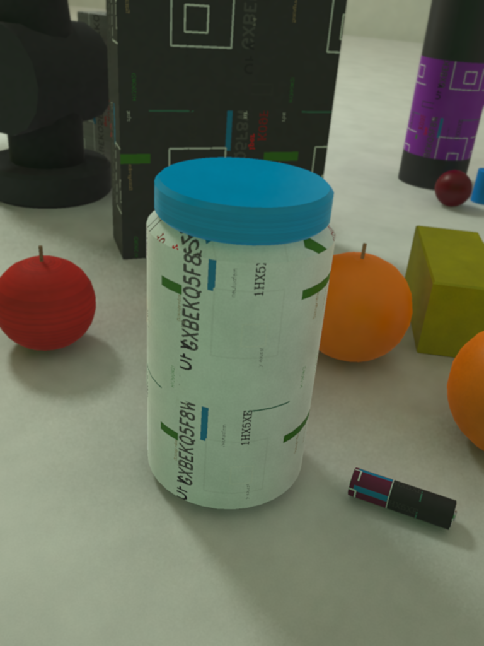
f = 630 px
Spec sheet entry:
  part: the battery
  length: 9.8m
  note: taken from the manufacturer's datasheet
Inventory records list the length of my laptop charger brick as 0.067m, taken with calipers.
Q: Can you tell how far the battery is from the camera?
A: approx. 0.299m
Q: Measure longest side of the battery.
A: That 9.8m doesn't fit this picture. I'd estimate 0.051m.
